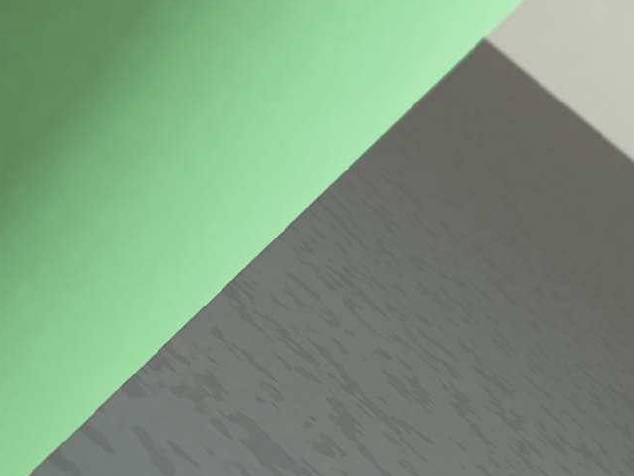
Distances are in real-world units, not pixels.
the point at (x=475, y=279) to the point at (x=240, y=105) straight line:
438 mm
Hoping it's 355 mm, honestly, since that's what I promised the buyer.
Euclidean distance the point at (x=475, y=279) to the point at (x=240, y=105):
438 mm
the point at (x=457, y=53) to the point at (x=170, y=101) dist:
37 mm
